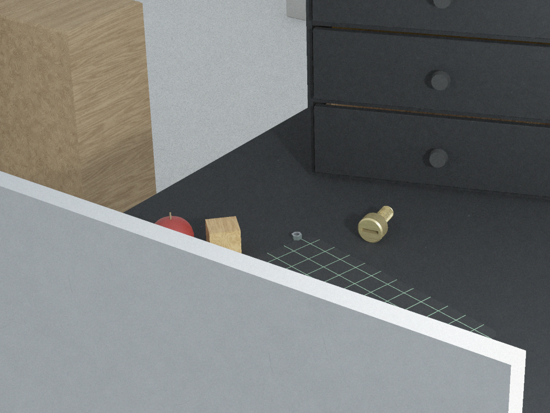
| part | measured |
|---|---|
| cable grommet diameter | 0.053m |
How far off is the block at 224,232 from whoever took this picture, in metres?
1.89m
